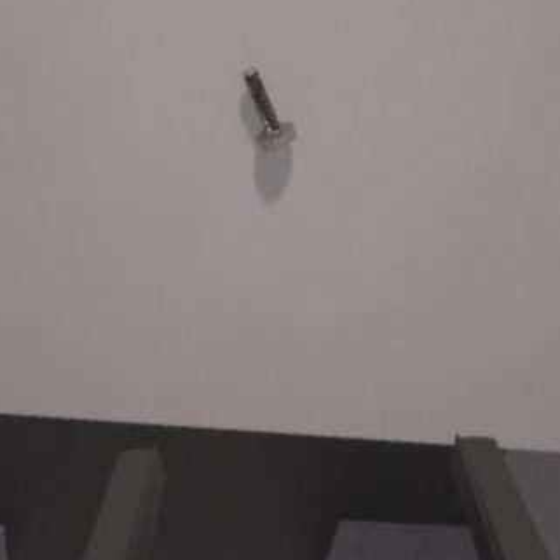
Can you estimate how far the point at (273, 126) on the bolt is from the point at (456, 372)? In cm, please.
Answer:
21.2 centimeters
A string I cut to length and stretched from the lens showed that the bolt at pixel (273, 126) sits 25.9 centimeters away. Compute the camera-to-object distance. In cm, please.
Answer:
25.9 centimeters
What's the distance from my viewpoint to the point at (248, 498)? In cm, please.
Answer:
201.5 centimeters
